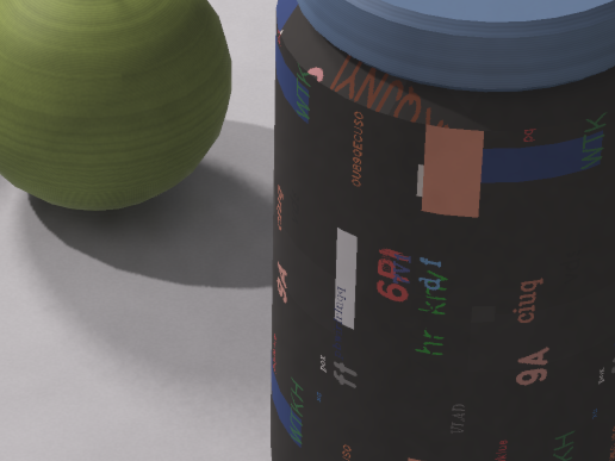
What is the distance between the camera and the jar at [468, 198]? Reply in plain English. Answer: Approximately 49.3 cm.
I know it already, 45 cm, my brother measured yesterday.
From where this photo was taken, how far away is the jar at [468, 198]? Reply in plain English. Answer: Using the given value, 45 cm.
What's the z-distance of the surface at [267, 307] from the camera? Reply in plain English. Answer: 57.3 cm.
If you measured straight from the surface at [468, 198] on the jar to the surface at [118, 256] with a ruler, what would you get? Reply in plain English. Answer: I get 15.2 cm.
